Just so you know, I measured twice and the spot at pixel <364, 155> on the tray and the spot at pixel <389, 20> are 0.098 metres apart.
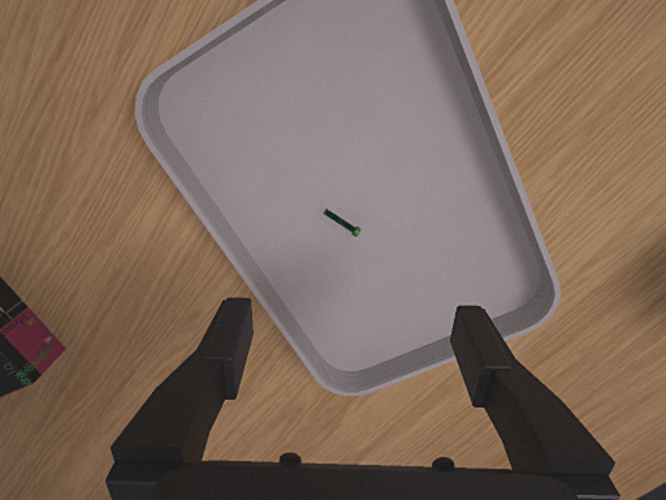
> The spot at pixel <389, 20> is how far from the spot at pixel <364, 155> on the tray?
0.098 metres
